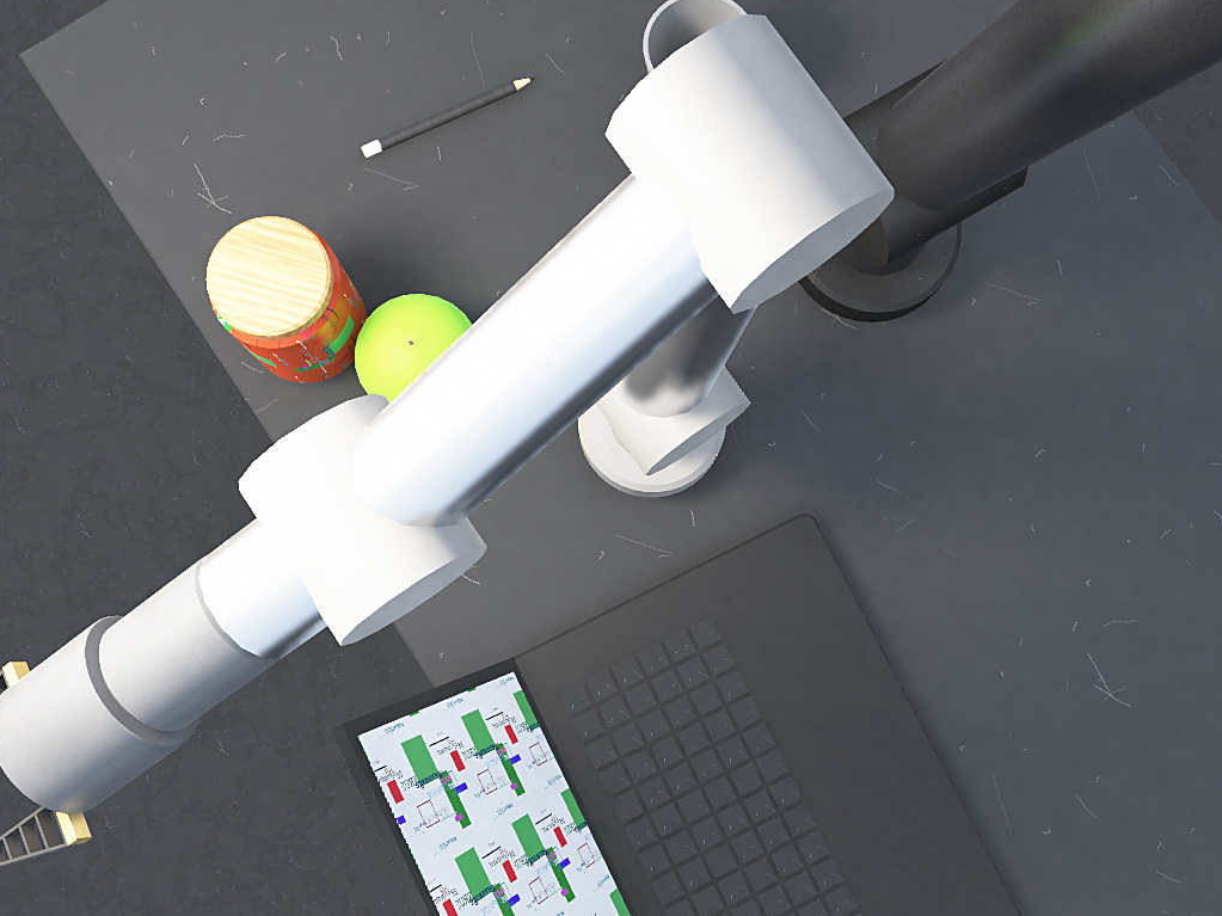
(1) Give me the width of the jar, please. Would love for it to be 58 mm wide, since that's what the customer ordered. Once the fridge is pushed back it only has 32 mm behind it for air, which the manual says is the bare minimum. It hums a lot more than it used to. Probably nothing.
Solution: About 79 mm
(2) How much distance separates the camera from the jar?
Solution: About 897 mm
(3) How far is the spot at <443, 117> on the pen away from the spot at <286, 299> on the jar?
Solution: About 217 mm
